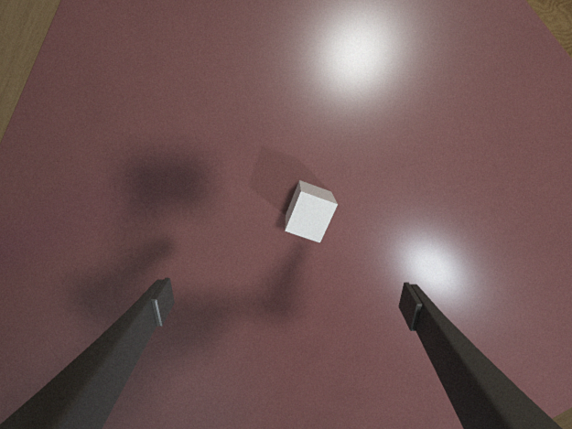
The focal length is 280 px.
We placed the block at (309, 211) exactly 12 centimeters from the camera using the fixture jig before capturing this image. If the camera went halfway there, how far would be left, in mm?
Going by the figure you gave, it's 60 mm.
